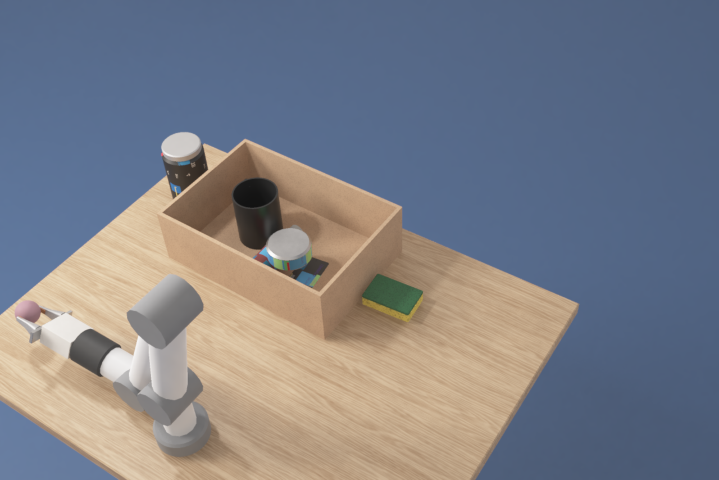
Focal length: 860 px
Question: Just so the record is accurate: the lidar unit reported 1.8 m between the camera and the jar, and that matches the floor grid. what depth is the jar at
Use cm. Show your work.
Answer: Depth ≈ 180.0 cm, as given
Answer: 180.0 cm
